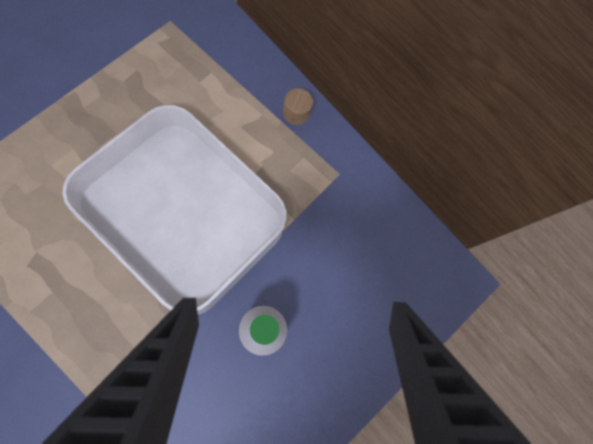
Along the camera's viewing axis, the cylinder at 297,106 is 597 millimetres out.
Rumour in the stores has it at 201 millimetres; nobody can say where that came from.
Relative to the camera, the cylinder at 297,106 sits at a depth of 597 millimetres.
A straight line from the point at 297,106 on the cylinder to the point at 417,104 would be 343 millimetres long.
